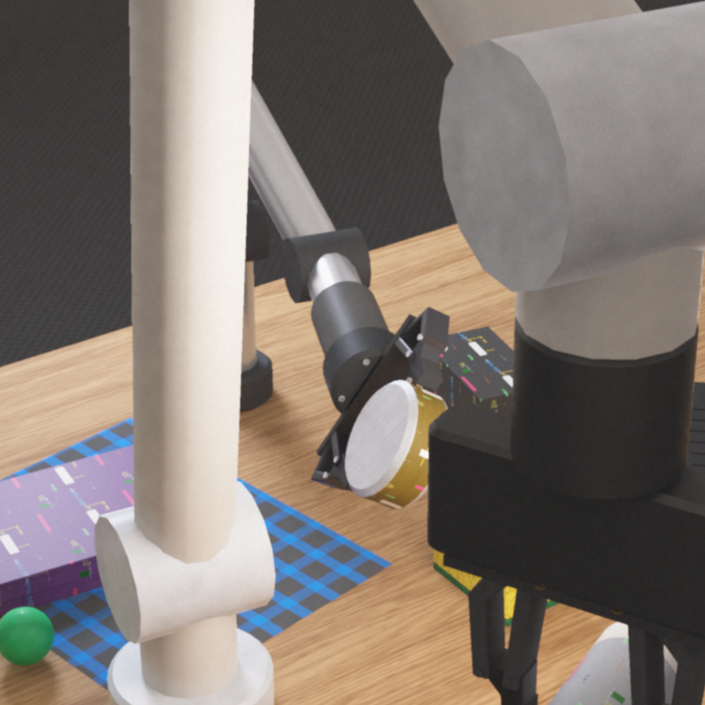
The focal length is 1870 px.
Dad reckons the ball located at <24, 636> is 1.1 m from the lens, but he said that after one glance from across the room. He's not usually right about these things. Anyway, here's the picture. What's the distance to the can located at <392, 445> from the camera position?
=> 1.26 m
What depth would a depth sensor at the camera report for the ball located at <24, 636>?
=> 1.365 m
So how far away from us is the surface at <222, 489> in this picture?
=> 1.218 m
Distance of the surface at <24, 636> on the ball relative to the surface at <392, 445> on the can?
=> 0.32 m
